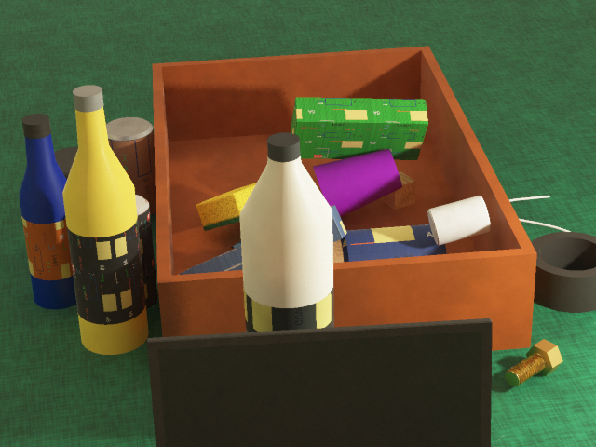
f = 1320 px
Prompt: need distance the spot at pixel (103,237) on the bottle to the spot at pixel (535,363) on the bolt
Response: 47.4 centimetres

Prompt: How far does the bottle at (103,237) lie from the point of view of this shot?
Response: 139.4 centimetres

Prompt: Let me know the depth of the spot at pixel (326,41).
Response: 227.4 centimetres

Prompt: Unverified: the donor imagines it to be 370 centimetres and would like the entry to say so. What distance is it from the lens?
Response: 227.4 centimetres

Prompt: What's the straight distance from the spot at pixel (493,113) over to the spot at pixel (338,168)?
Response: 41.5 centimetres

